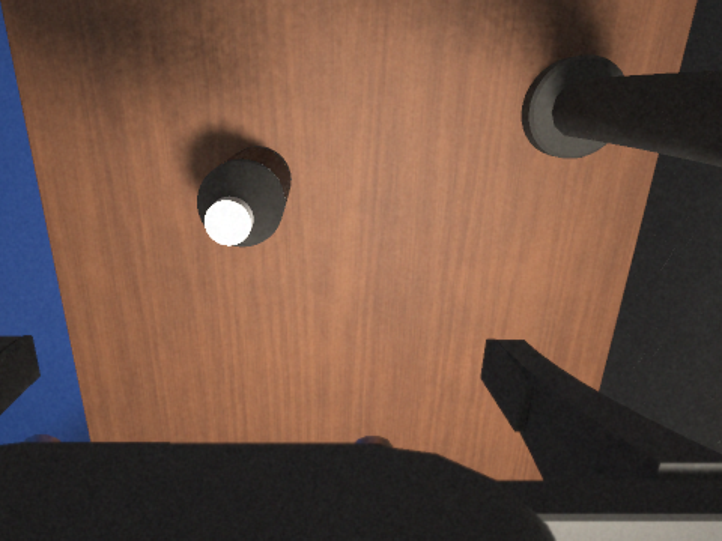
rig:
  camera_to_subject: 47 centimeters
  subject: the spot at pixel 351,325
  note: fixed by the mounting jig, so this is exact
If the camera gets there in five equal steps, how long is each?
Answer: 9.4 centimeters
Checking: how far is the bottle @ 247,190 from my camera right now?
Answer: 28.5 centimeters
